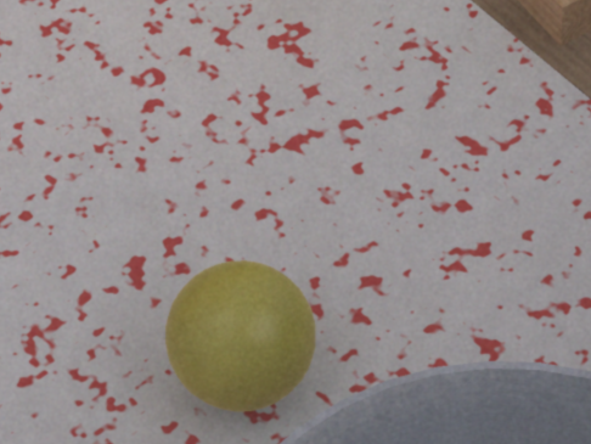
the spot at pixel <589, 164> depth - 1135 millimetres.
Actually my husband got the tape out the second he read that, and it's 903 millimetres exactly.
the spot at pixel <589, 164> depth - 903 millimetres.
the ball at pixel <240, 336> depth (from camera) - 817 millimetres.
